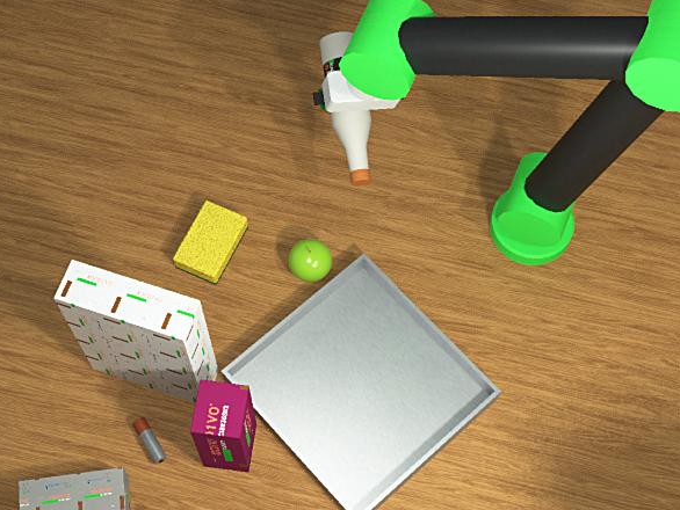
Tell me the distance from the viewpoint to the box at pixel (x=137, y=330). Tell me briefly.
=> Roughly 1.59 m.
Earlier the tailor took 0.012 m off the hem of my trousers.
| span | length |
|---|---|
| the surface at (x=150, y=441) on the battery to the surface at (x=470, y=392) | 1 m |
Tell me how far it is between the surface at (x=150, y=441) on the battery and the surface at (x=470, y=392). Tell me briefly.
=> 1 m, as you mentioned.
